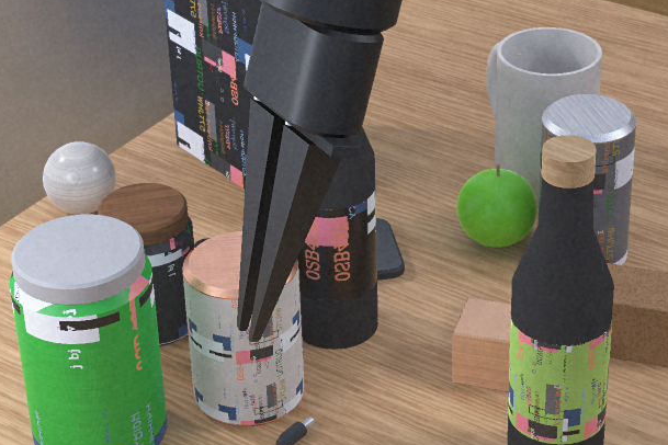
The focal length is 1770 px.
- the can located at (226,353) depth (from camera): 112.5 centimetres
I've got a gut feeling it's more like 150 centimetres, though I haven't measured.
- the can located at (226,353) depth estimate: 112.5 centimetres
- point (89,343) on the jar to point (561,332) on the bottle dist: 28.1 centimetres
